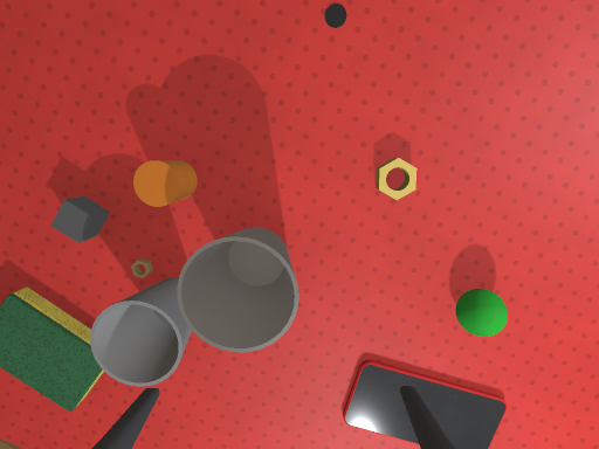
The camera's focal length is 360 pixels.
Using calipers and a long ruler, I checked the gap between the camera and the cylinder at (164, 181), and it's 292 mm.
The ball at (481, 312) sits 314 mm from the camera.
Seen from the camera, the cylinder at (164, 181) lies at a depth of 292 mm.
